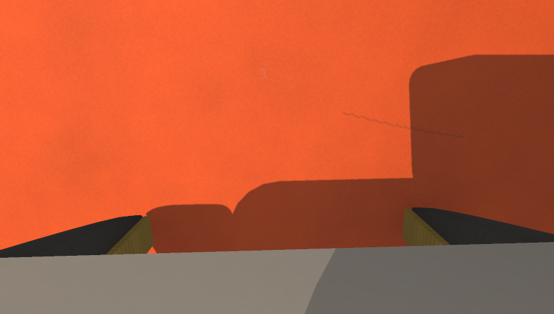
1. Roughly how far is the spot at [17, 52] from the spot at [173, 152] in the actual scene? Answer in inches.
roughly 2.3 in
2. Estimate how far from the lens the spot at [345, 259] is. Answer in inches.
roughly 1.4 in
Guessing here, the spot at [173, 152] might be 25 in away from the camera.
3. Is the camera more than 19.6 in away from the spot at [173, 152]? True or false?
false
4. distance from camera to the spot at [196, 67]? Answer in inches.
roughly 3.9 in
